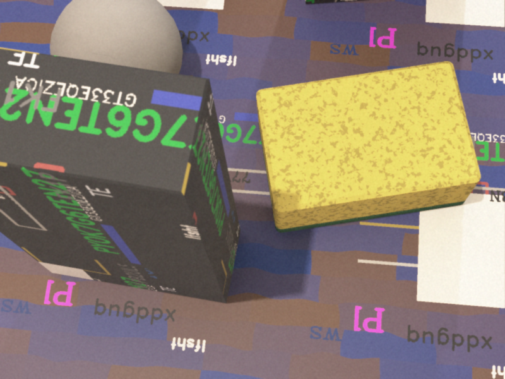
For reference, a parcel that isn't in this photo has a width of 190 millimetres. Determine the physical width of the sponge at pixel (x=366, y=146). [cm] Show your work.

Depth: about 39.3 cm
Opposite edges: (264, 162), (469, 130)
Size in the image = sqrt((469 - 264)^2 + (162 - 130)^2) = 207 px
Focal length: about 820 px
Physical size = depth * size in the image / focal length = 39.3 * 207 / 820 = 9.9 cm
